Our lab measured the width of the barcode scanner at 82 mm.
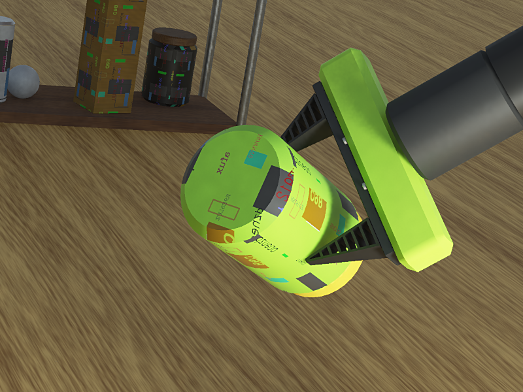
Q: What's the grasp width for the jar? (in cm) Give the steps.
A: Distance from the camera ≈ 89.9 cm
Edge pixels: (238, 262), (311, 165)
Apparent size = sqrt((311 - 238)^2 + (262 - 165)^2) = 121 px
Focal length ≈ 1520 px
Physical size = distance from the camera * apparent size / focal length = 89.9 * 121 / 1520 = 7.2 cm
